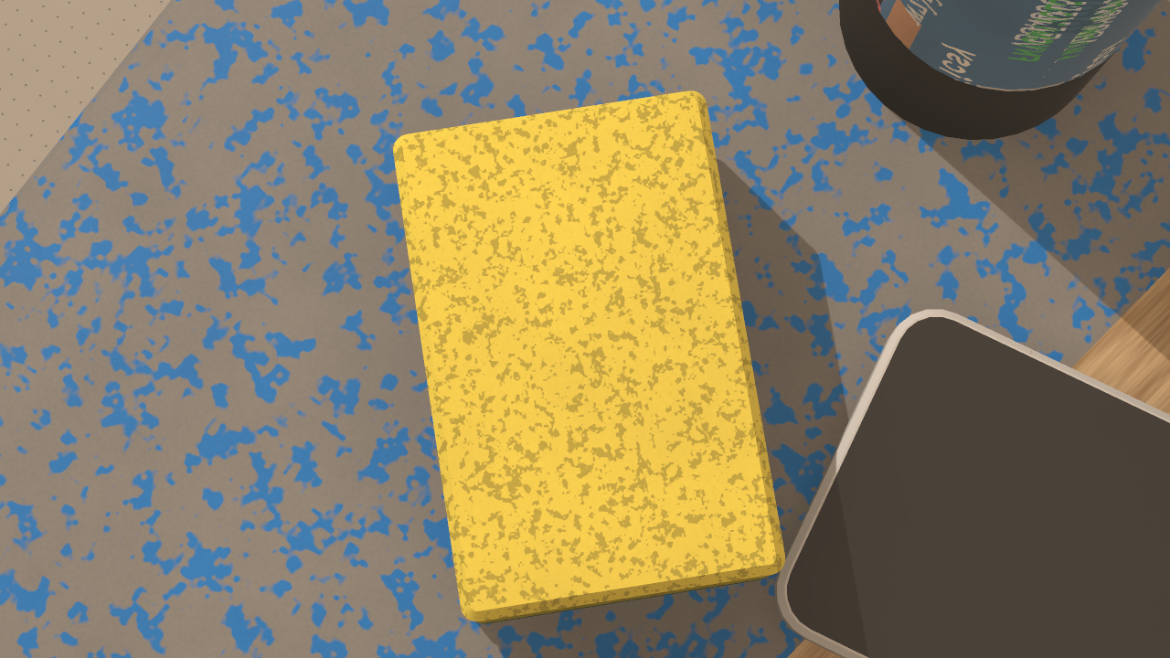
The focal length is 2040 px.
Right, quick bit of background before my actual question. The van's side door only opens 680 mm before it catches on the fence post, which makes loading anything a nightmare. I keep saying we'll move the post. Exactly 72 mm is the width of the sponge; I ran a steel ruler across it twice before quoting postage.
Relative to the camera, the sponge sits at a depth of 454 mm.
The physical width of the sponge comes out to 72 mm.
